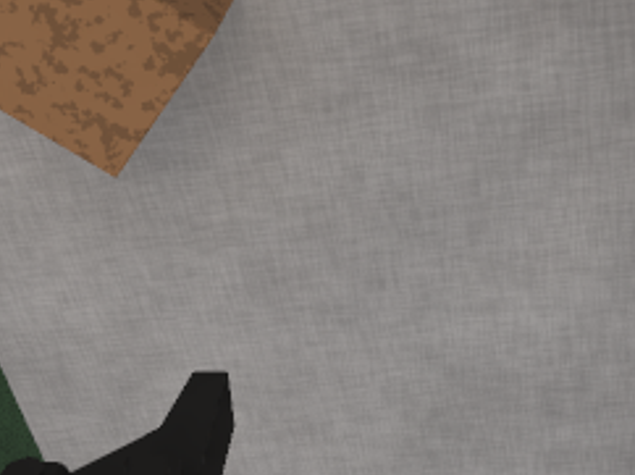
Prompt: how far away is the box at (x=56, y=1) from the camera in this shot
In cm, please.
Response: 22 centimetres.

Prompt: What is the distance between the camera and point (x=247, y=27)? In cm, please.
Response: 26.8 centimetres.

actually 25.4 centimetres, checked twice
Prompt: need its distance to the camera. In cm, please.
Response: 25.4 centimetres.

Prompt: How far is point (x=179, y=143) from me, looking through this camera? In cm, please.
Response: 27.9 centimetres.

